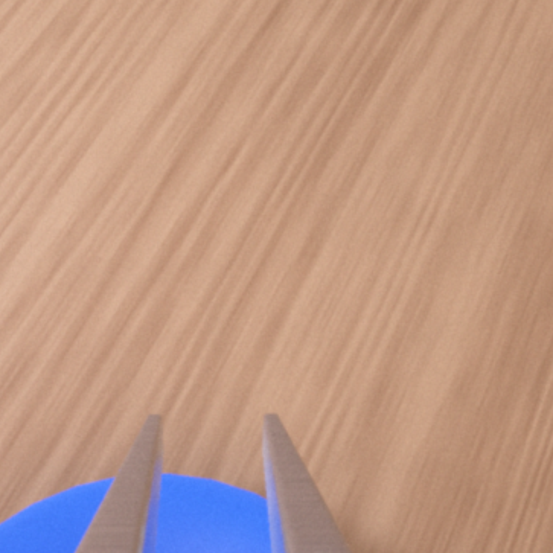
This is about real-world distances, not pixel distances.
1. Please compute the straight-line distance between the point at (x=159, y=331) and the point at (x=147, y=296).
14 mm
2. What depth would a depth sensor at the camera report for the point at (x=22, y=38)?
277 mm
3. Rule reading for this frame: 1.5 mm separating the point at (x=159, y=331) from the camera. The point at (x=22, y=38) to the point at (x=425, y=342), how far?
204 mm
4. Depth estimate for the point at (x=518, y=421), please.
261 mm
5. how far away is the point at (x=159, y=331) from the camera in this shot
It looks closer to 245 mm, so I'd double-check that 1.5 mm.
